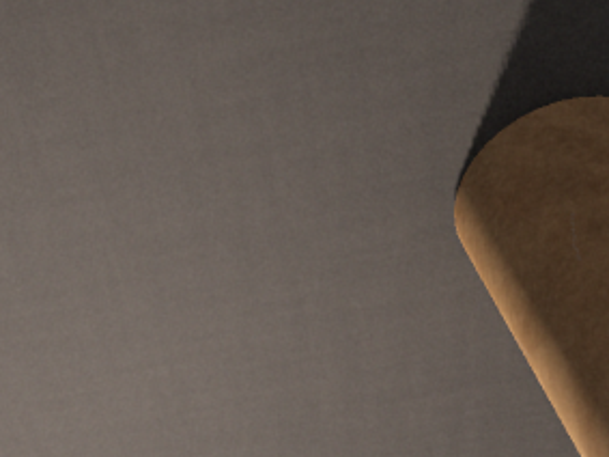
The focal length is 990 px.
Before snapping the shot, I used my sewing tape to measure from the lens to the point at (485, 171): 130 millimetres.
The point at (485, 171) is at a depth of 130 millimetres.
